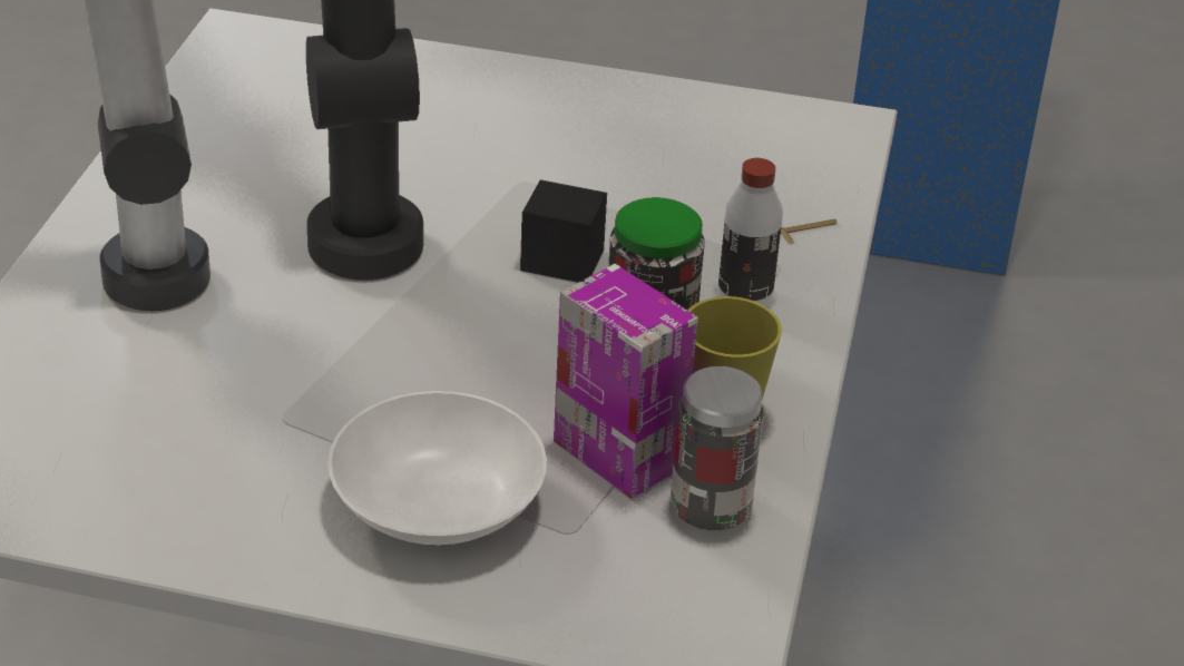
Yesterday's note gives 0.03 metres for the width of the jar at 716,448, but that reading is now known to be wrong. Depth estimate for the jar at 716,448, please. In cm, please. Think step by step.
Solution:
Actual size ≈ 6.7 cm
Edge pixels: (675, 443), (759, 453)
Apparent size = √((759 − 675)² + (453 − 443)²) = 85 px
Focal length ≈ 2110 px
Depth = focal length × actual size ÷ apparent size = 2110 × 6.7 ÷ 85 = 166.3 cm
